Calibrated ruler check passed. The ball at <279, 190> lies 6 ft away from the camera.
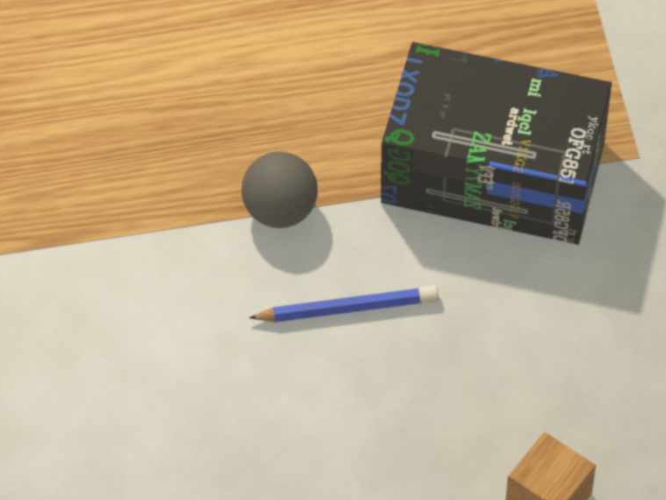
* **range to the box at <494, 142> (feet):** 6
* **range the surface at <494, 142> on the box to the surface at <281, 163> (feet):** 0.5
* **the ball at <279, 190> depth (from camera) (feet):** 6
